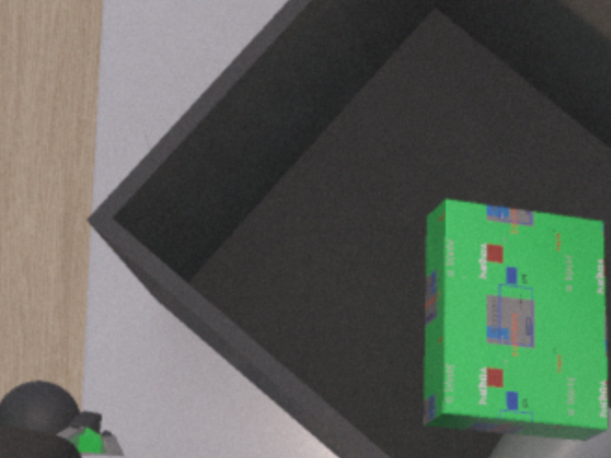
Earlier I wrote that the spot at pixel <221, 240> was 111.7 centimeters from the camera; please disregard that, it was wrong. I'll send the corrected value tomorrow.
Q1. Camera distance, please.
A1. roughly 103.7 centimeters

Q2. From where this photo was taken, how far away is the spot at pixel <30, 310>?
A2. roughly 166.9 centimeters

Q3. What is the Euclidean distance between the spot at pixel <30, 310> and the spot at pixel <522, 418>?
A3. roughly 87 centimeters

